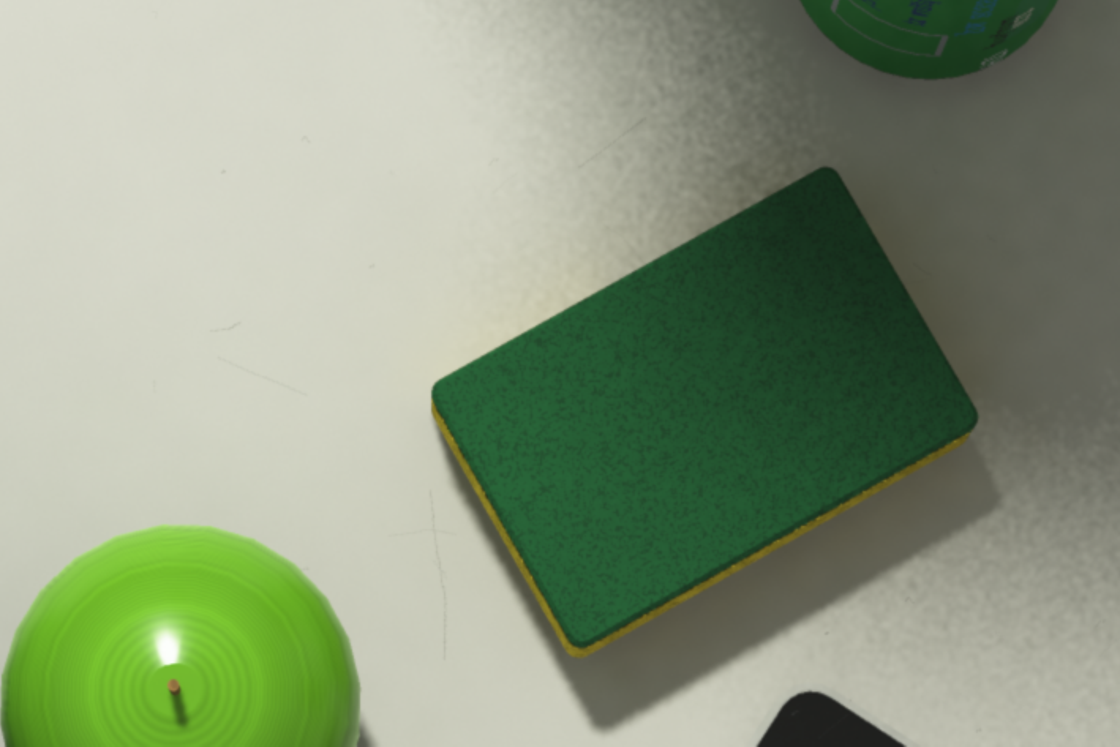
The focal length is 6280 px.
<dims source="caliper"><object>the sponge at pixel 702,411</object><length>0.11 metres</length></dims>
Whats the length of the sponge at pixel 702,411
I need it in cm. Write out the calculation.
True size = 11.0 cm (as stated)
So the length is 11.0 cm.
